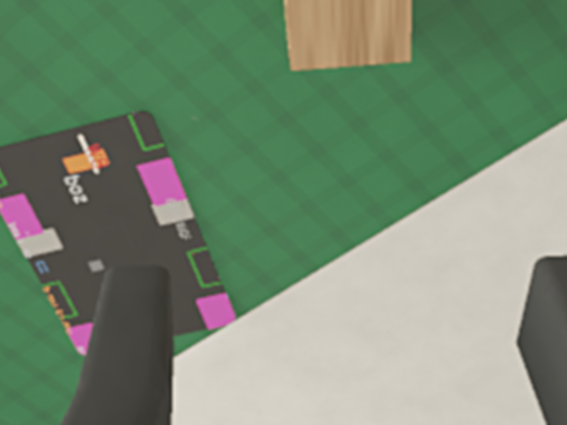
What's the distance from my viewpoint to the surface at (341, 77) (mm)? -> 261 mm
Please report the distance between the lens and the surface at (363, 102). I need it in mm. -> 266 mm
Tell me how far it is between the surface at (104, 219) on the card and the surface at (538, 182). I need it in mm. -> 1150 mm
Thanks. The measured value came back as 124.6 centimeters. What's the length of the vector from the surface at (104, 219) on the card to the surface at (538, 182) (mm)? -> 1246 mm
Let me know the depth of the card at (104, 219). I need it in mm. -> 311 mm
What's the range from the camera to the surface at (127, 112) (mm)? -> 286 mm
